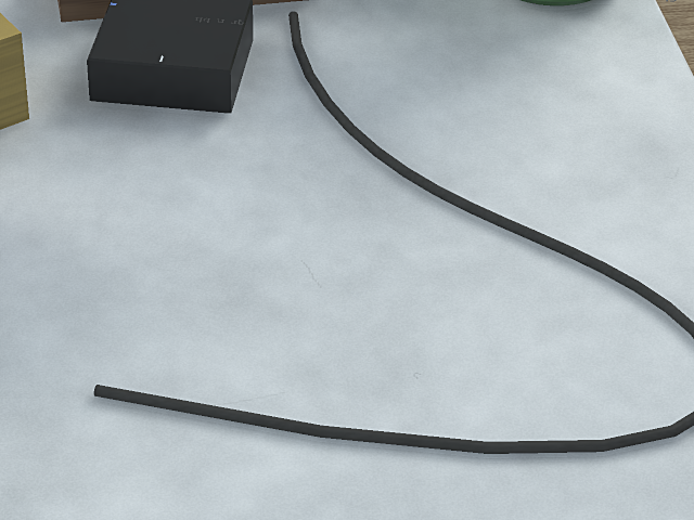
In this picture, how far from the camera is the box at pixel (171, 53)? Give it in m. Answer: 0.899 m
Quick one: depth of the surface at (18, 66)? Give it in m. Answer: 0.88 m
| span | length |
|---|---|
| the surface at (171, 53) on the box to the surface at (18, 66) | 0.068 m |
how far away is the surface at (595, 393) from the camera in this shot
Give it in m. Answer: 0.824 m
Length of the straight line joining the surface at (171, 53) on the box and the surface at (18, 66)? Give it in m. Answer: 0.068 m
